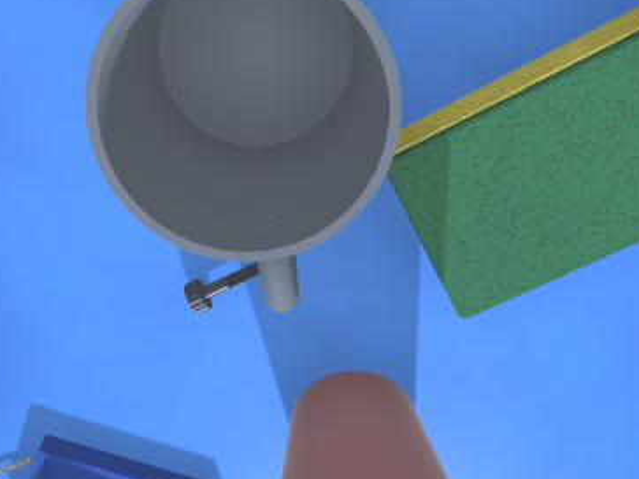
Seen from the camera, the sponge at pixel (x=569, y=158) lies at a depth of 27.4 centimeters.
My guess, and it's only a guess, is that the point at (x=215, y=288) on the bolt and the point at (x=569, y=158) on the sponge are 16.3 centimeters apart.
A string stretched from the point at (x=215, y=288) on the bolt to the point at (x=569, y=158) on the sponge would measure 14.9 centimeters.
